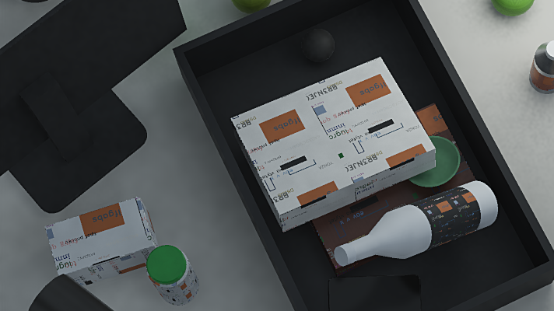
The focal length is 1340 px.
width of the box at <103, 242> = 16 centimeters
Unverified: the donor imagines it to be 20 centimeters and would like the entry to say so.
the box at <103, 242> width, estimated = 16 centimeters
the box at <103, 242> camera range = 213 centimeters
